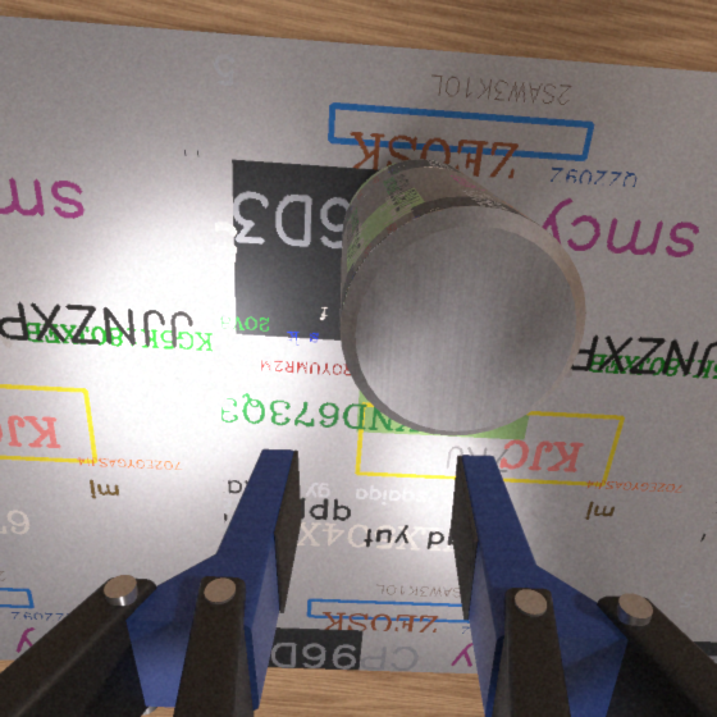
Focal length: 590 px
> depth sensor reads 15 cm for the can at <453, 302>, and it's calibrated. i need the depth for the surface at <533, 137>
roughly 24.9 cm
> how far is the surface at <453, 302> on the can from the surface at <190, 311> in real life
roughly 16.5 cm
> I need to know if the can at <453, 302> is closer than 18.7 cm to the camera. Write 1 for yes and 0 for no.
1
